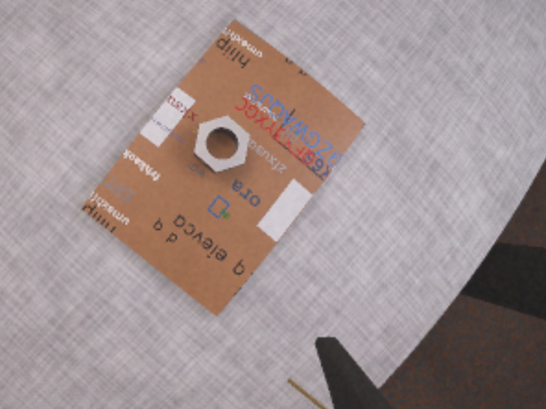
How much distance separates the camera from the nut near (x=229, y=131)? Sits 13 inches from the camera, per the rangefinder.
13 inches

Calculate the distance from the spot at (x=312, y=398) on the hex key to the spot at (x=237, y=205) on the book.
7 inches

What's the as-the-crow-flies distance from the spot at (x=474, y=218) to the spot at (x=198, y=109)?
11 inches

